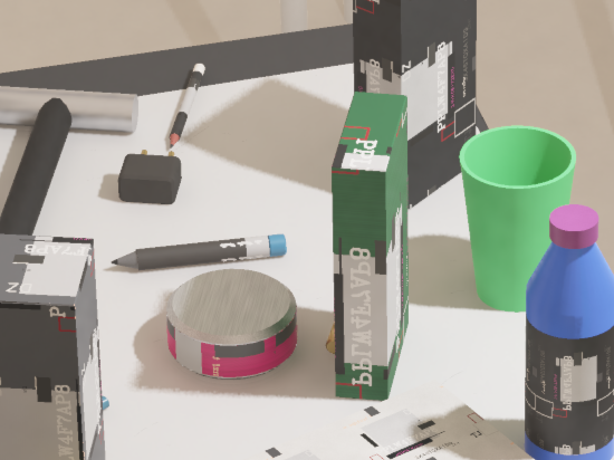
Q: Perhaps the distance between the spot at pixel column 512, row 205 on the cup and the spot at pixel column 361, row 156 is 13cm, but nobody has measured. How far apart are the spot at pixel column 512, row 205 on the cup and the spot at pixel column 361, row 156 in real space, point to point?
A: Straight line: 15cm.
